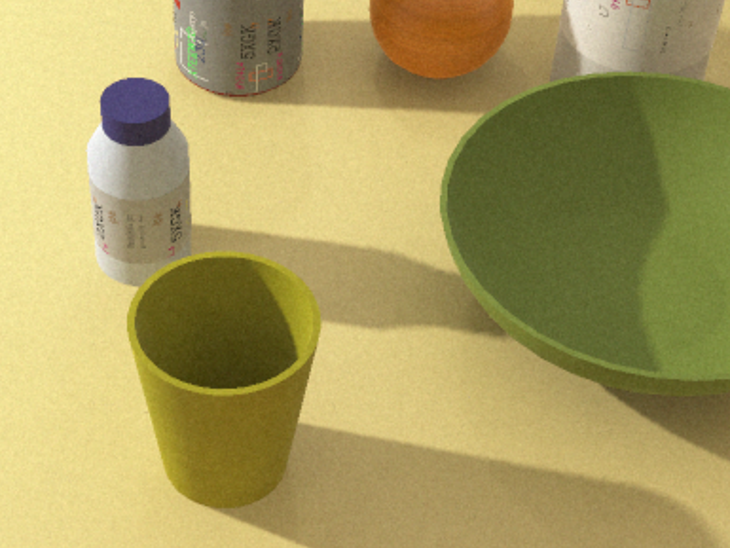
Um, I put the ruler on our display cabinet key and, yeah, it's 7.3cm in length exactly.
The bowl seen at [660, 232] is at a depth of 81.6cm.
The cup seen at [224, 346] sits 70.3cm from the camera.
